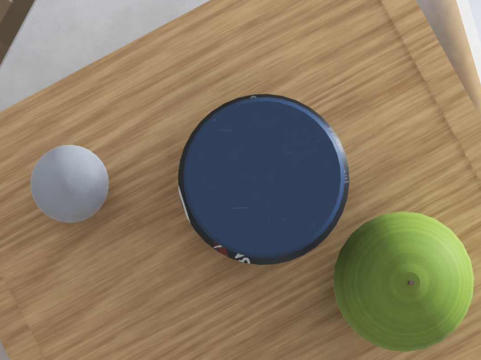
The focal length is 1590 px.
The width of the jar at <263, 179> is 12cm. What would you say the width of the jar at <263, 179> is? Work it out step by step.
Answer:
Real size = 12.0 cm (as stated)
There's nothing to calculate: the width is 12.0 cm.
